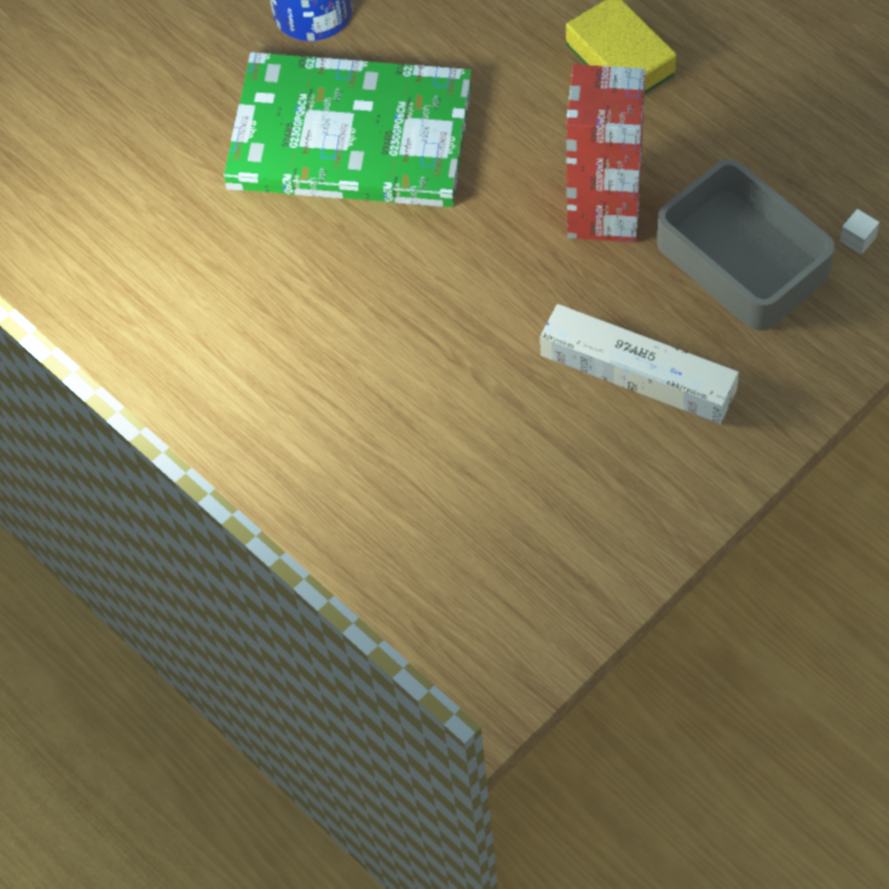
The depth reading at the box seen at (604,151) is 2.17 m.
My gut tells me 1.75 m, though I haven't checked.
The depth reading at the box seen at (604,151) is 2.17 m.
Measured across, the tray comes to 0.17 m.
